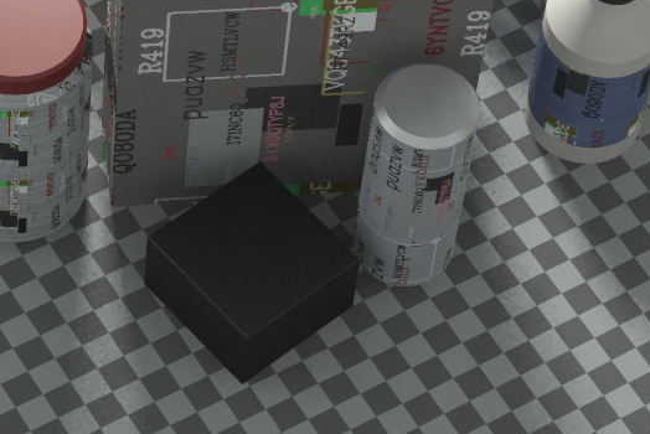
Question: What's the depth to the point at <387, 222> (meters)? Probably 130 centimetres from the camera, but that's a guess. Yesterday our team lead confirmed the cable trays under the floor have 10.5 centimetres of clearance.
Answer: about 1.8 m

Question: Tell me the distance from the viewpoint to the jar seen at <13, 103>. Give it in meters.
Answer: about 1.74 m

